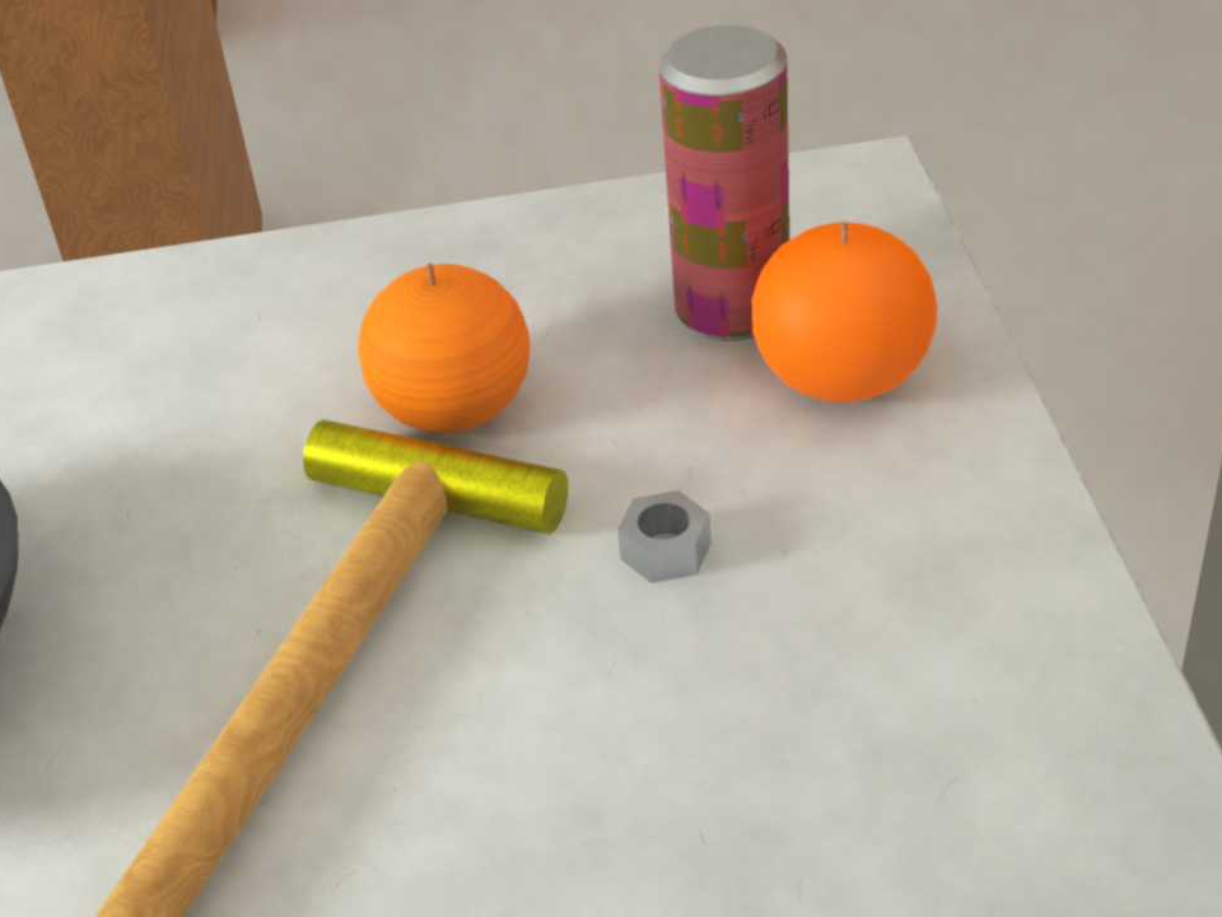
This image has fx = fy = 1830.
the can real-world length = 138 mm
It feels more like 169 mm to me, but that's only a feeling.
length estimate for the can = 138 mm
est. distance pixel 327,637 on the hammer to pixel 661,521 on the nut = 144 mm
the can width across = 51 mm
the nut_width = 36 mm
